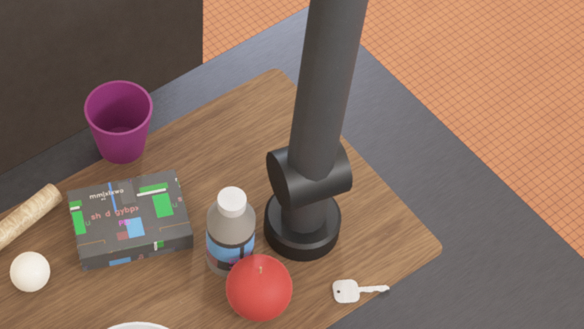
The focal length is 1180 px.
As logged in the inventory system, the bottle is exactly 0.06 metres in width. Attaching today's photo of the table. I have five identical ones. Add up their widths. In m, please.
0.3 metres
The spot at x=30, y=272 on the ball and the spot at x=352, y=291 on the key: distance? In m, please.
0.42 metres
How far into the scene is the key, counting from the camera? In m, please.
1.54 metres
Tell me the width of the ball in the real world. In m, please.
0.05 metres
